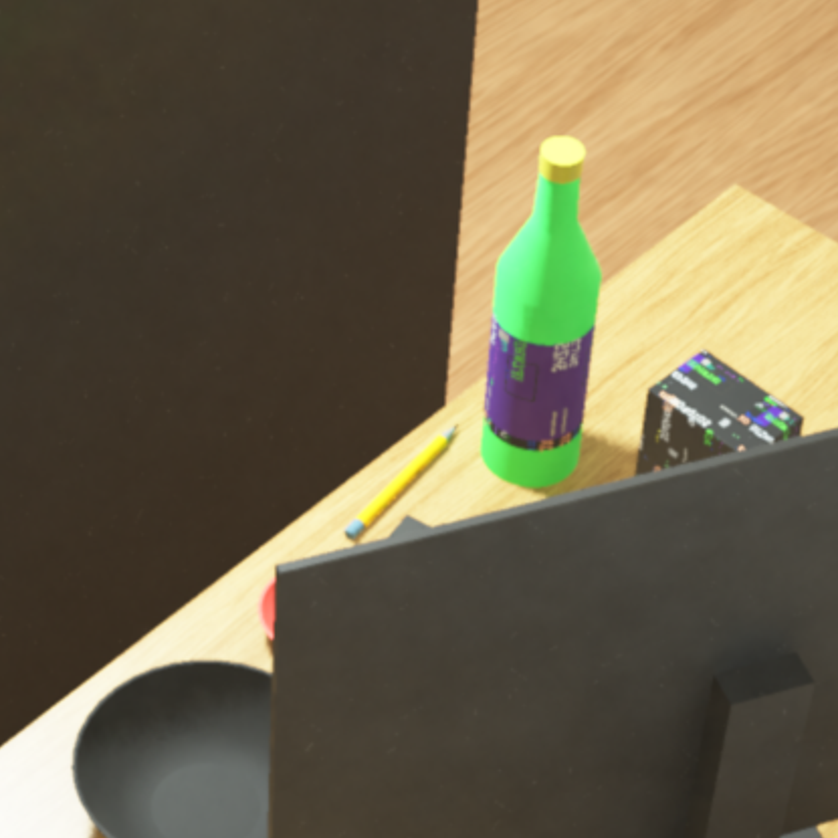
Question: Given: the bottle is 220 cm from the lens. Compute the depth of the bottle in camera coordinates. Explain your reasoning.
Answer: Depth = 220.0 cm (your figure)
No estimate is needed, so the answer is 220.0 cm.
